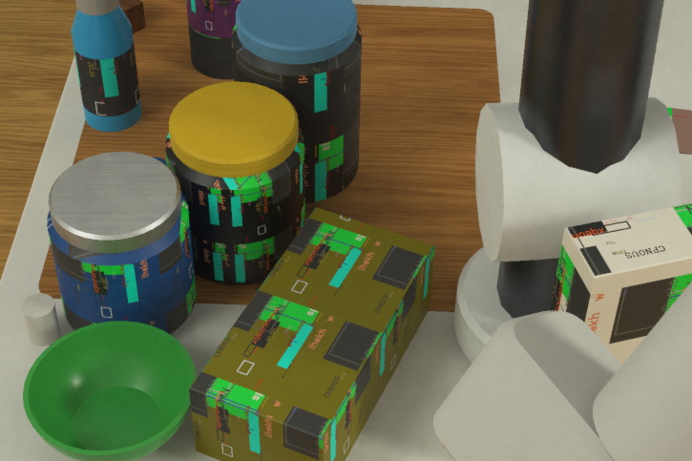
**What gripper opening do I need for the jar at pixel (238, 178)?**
8.1 centimeters.

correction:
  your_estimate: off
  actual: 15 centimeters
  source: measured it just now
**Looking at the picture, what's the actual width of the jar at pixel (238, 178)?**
15 centimeters.

